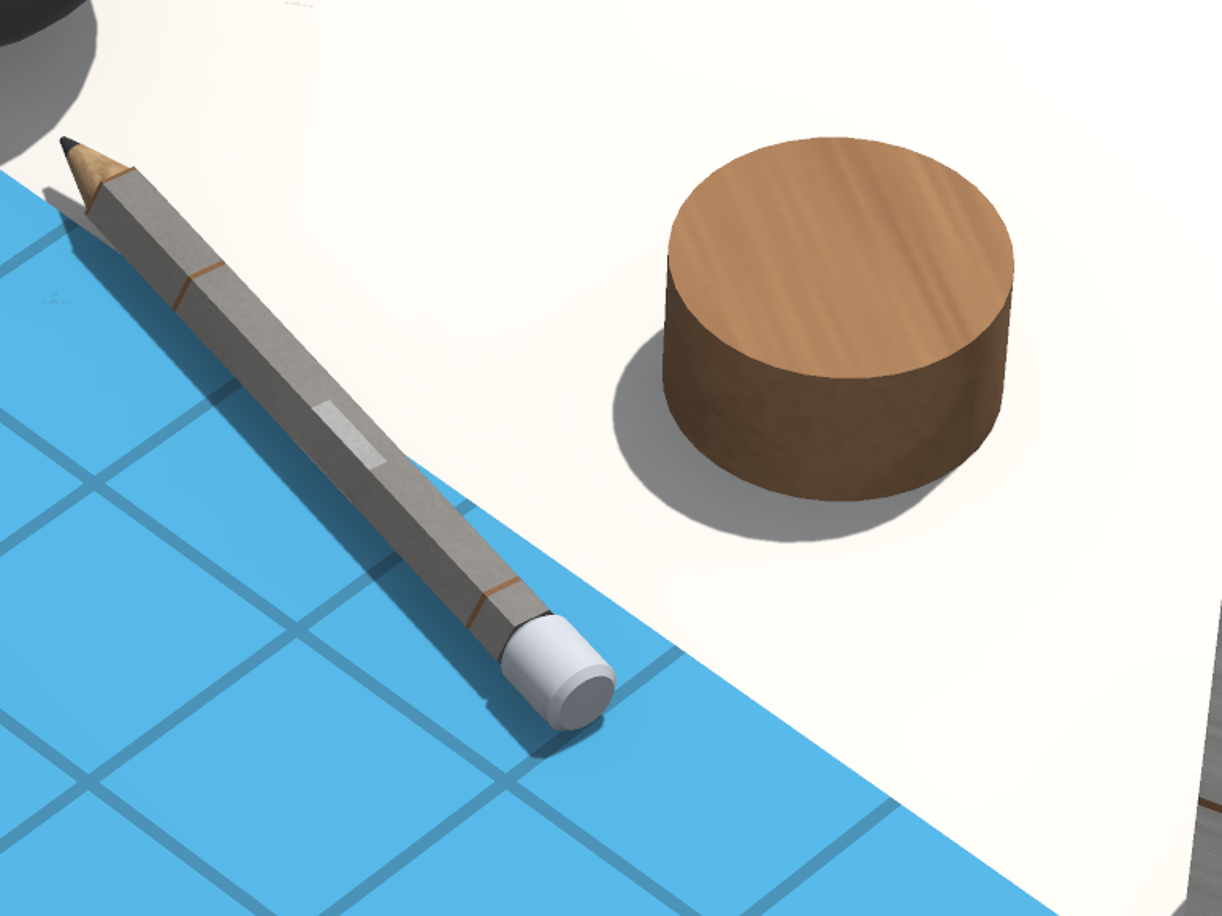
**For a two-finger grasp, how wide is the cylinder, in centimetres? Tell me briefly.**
Around 4 cm across.

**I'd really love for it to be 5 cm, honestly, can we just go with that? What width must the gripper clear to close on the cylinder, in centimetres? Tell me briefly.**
Roughly 4 cm.

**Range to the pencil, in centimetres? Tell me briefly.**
The camera is 102 cm from the pencil.

